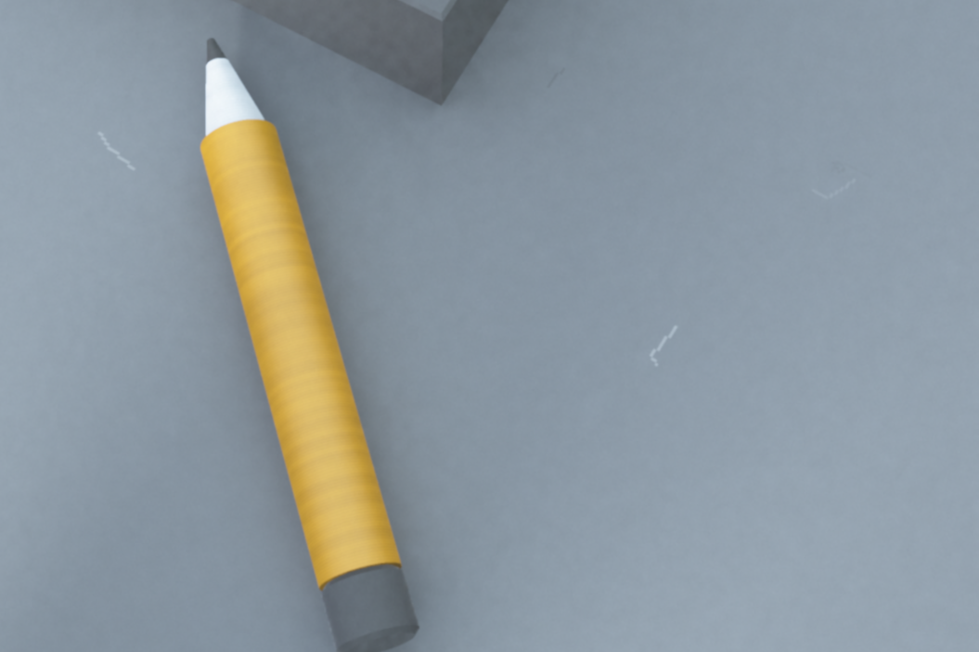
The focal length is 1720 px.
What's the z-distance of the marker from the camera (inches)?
11.4 inches

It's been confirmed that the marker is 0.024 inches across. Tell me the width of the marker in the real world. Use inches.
0.024 inches can't be right. It looks like about 0.5 inches.

